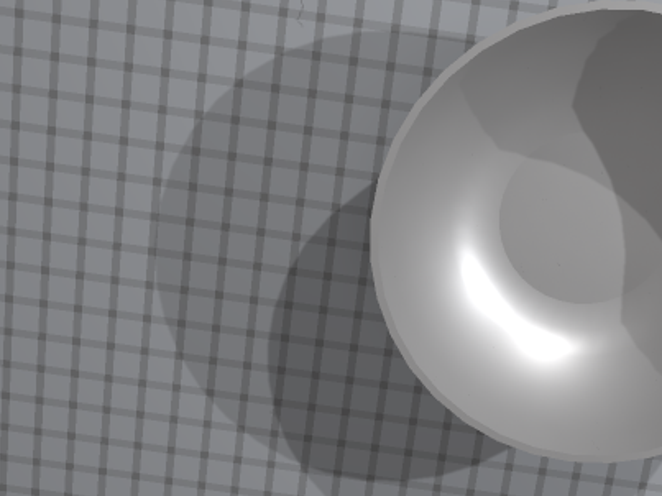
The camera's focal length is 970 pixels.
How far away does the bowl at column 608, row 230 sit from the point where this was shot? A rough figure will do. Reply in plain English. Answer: The bowl at column 608, row 230 sits 39cm from the camera.
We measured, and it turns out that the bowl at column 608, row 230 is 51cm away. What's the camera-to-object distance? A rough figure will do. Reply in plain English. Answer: The z-distance from the camera to the bowl at column 608, row 230 is 51cm.
